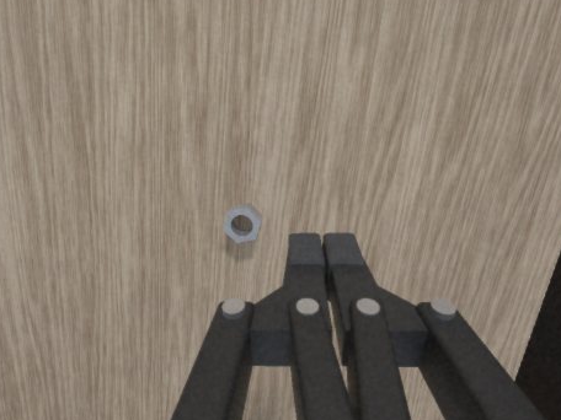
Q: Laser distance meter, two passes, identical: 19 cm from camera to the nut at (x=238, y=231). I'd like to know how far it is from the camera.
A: 19 cm.
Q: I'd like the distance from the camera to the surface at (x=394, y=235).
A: 19.1 cm.
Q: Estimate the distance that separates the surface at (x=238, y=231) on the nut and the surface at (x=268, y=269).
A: 3.2 cm.
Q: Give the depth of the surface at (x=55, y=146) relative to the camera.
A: 18.8 cm.
